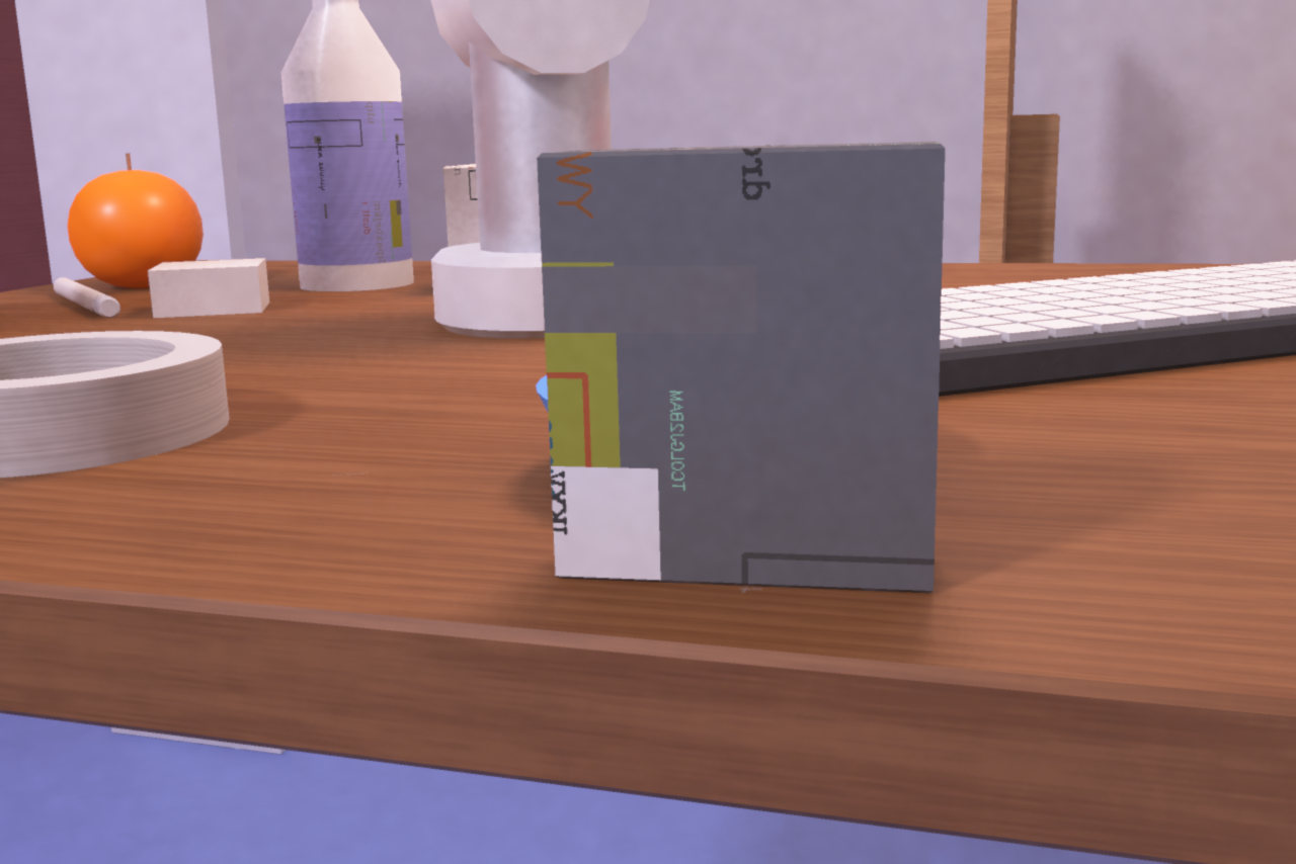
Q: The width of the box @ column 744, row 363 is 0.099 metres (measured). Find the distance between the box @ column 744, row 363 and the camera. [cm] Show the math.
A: Actual span ≈ 9.9 cm (given)
Edges: (546, 367), (939, 367)
Span in pixels = 939 - 546 = 393 px
Focal length ≈ 1280 px
Distance from the camera = focal length * actual span / span in pixels = 1280 * 9.9 / 393 = 32.2 cm
